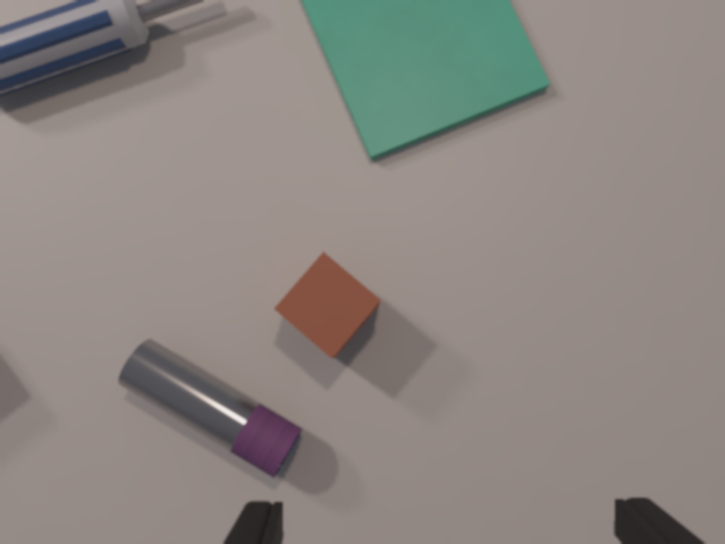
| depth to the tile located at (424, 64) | 10.2 in |
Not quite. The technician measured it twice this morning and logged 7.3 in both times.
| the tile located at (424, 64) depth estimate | 7.3 in |
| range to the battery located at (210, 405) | 6.3 in |
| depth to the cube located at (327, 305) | 6.3 in |
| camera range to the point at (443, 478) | 6.8 in |
